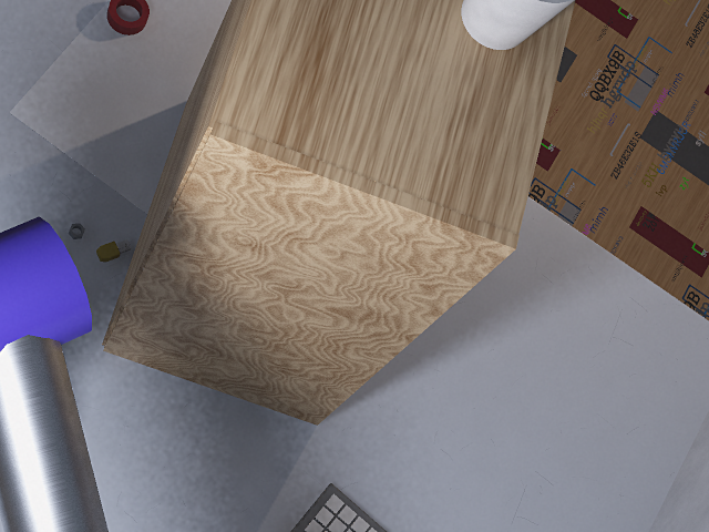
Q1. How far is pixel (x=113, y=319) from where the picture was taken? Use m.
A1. 1.69

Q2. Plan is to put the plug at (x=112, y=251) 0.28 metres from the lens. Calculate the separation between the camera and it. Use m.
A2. 1.79

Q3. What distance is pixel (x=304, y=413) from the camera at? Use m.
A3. 1.78

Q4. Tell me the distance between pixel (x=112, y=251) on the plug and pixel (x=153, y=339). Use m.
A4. 0.16

